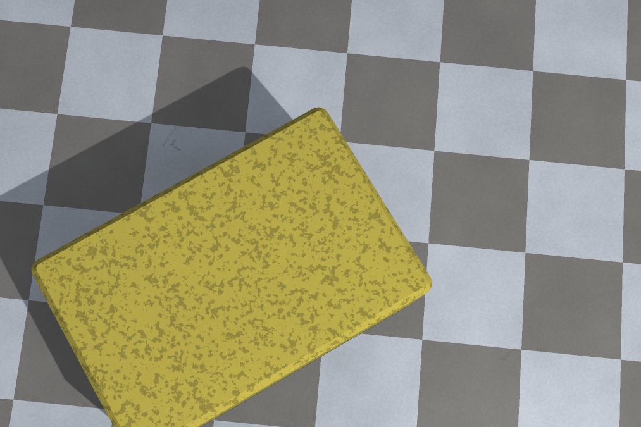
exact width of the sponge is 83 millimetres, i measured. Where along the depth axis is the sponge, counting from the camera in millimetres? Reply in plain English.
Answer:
287 millimetres.
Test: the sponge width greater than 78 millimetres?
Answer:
yep
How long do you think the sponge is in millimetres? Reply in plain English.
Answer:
126 millimetres end to end.
